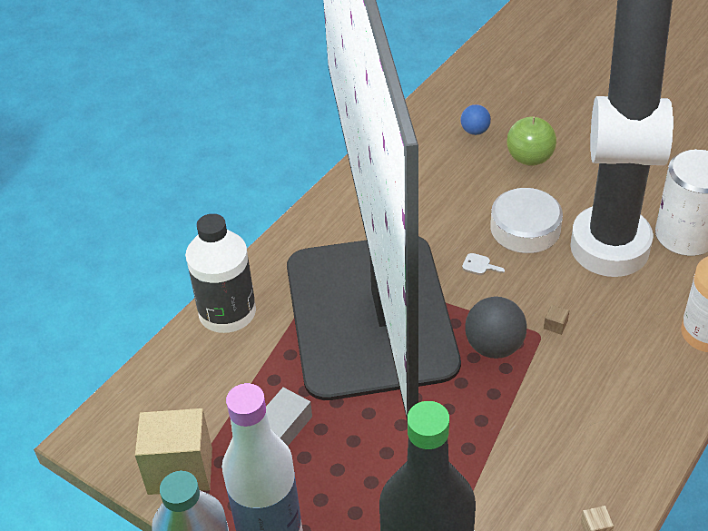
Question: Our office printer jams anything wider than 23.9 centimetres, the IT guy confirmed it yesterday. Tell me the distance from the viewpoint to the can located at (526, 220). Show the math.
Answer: Physical size ≈ 8.3 cm
Edges: (491, 220), (561, 220)
Size in the image = 561 - 491 = 70 px
Focal length ≈ 1110 px
Depth = focal length * physical size / size in the image = 1110 * 8.3 / 70 = 131.6 cm
